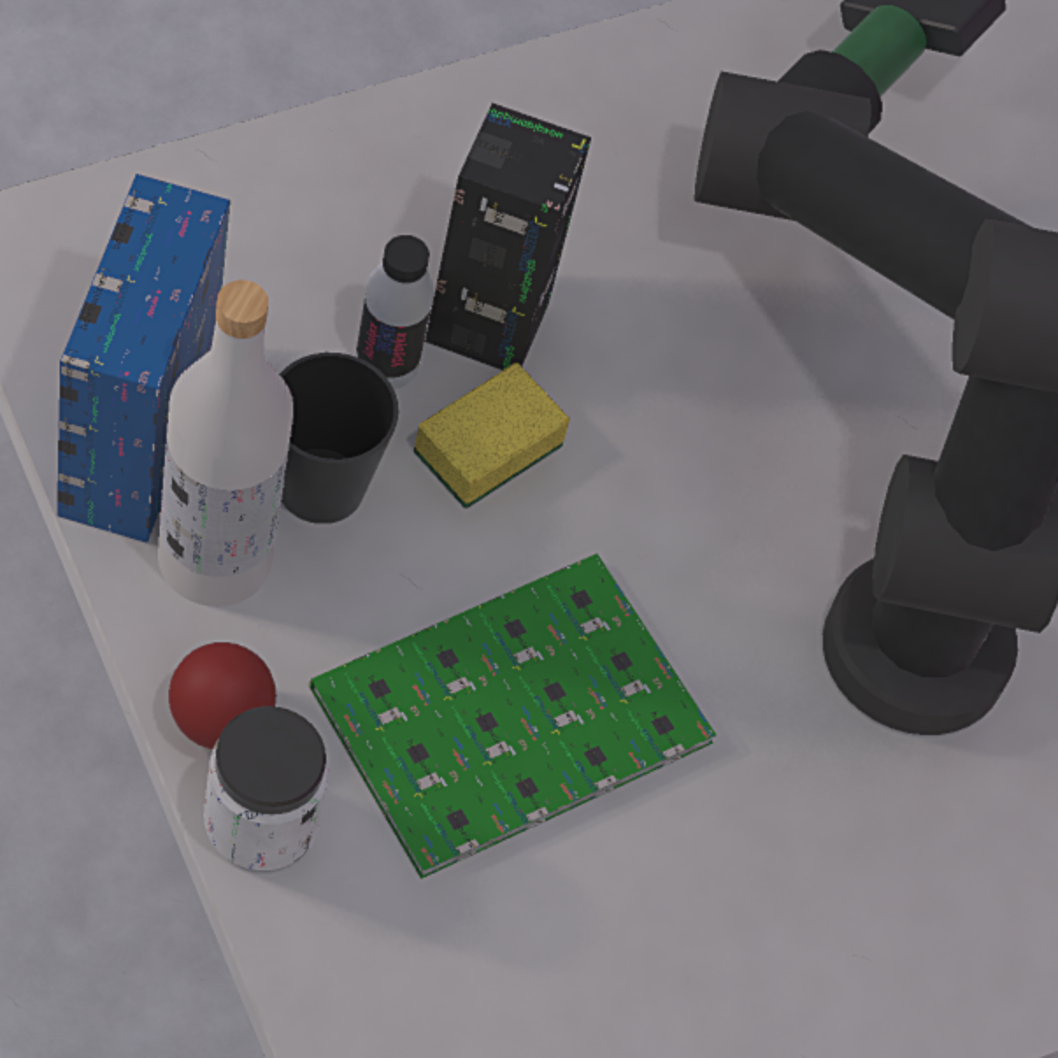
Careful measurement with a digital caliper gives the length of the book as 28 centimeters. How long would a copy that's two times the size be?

That would be 56 centimeters.

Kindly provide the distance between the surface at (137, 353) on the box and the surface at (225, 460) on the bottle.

A string stretched from the surface at (137, 353) on the box to the surface at (225, 460) on the bottle would measure 12 centimeters.

